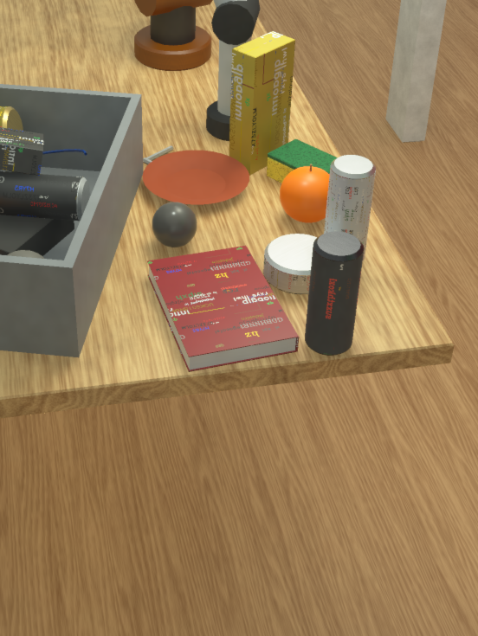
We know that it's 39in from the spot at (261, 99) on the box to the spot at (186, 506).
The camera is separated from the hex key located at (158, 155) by 76in.
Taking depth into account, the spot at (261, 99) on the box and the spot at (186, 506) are 39in apart.
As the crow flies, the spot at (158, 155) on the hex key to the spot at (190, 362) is 24in.
